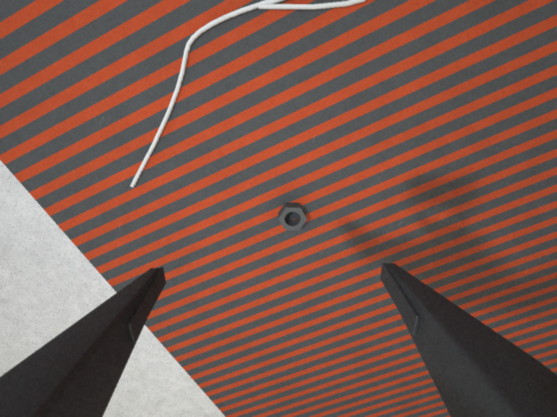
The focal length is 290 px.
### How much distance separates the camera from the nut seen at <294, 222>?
387 mm

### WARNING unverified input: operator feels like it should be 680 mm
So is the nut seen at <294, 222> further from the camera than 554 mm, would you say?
No

